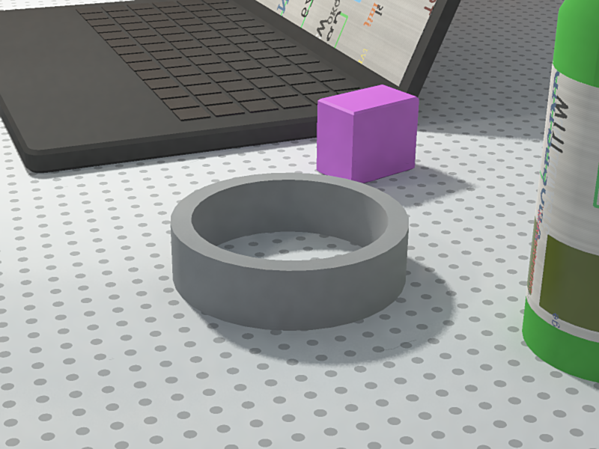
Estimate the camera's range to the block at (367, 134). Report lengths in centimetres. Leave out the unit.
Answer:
49.3
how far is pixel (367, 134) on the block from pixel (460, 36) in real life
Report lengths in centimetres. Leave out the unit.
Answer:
29.5
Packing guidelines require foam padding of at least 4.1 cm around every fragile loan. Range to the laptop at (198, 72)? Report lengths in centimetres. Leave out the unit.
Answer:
62.4
